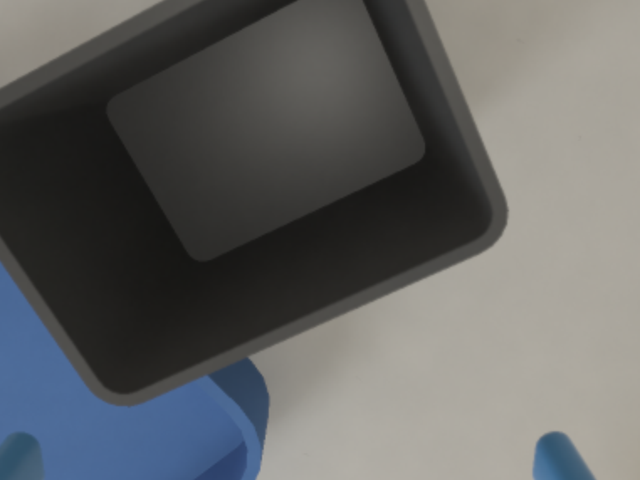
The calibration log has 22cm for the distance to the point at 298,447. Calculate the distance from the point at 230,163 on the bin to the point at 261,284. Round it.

5cm

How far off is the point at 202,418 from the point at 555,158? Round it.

15cm

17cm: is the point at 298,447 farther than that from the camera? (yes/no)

yes

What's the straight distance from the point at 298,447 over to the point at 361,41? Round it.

15cm

